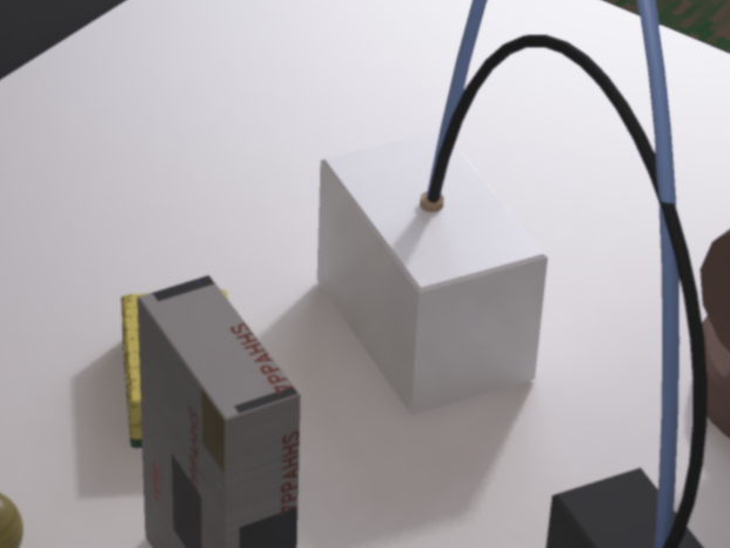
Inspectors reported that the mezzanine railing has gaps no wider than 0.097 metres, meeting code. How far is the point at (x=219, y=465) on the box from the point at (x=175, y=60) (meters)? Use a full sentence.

Taking depth into account, the point at (x=219, y=465) on the box and the point at (x=175, y=60) are 0.543 metres apart.

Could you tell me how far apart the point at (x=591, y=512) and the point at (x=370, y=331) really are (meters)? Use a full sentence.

The 3D distance between the point at (x=591, y=512) and the point at (x=370, y=331) comes to 0.21 metres.

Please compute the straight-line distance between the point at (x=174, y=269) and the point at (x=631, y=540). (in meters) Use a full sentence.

Between the point at (x=174, y=269) and the point at (x=631, y=540), the distance is 0.369 metres.

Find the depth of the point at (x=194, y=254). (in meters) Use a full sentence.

Relative to the camera, the point at (x=194, y=254) sits at a depth of 1.44 metres.

